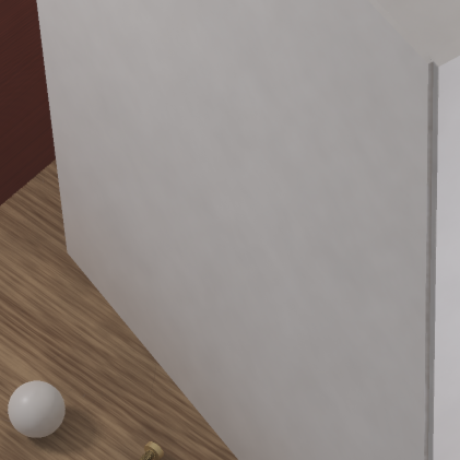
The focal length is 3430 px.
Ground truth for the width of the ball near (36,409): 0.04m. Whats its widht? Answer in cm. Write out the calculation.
Actual size = 4.0 cm (from the question)
There's nothing to calculate: the width is 4.0 cm.
